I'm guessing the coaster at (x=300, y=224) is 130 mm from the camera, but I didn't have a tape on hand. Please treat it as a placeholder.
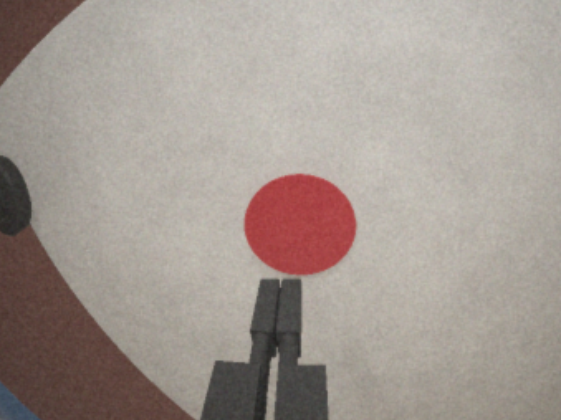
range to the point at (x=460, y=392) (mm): 339
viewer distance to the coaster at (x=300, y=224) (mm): 238
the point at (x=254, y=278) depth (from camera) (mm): 269
